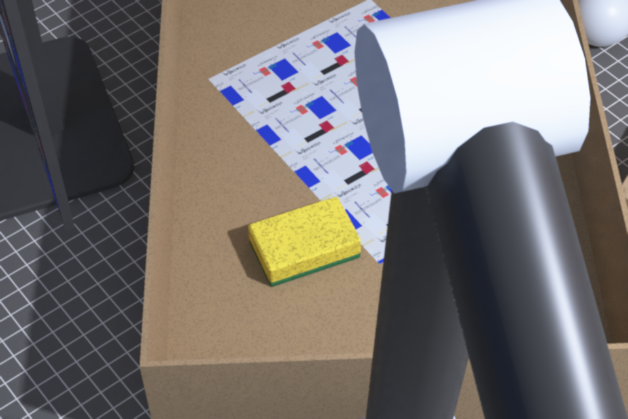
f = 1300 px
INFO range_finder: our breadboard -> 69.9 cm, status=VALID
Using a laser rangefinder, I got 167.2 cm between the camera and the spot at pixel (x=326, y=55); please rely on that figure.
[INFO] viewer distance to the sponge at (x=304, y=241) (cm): 144
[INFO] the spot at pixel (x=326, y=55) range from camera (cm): 167.2
